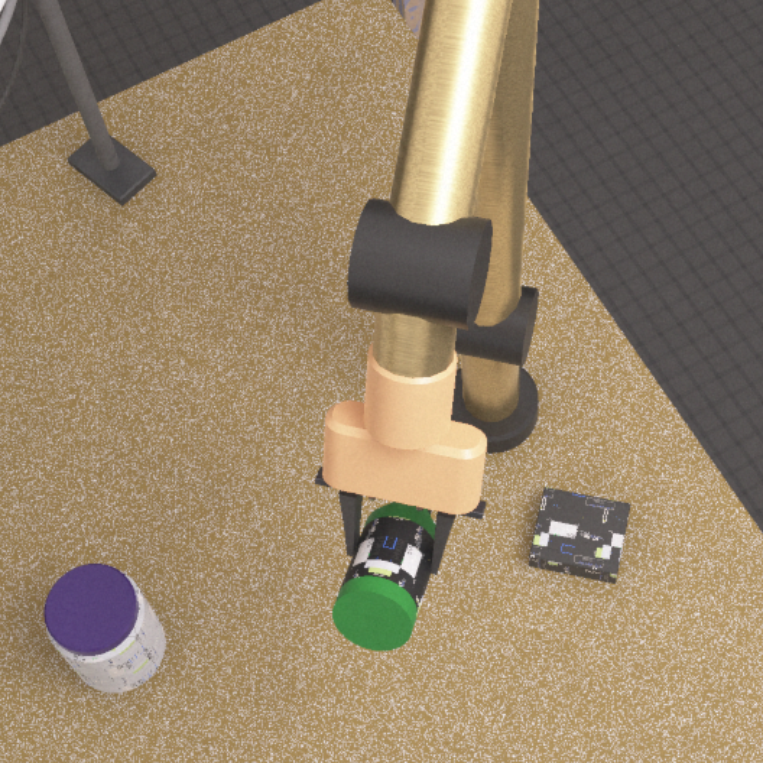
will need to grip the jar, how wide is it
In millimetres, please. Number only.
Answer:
86
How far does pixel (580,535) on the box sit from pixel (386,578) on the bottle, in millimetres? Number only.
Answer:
427
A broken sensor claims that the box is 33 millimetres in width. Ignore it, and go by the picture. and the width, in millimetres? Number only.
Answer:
80
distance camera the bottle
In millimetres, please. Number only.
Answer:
1102
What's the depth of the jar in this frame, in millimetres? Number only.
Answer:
1379
